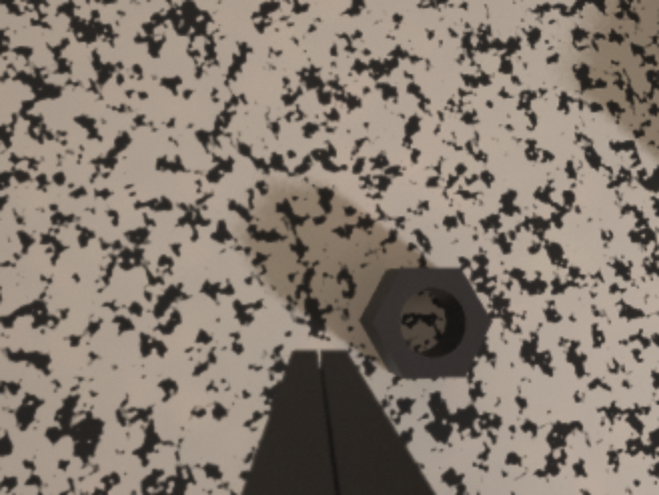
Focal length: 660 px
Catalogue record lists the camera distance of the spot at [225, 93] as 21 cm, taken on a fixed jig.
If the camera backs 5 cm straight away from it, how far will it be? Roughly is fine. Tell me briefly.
That comes to 26 cm.
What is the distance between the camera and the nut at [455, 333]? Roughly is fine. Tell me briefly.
The z-distance from the camera to the nut at [455, 333] is 21 cm.
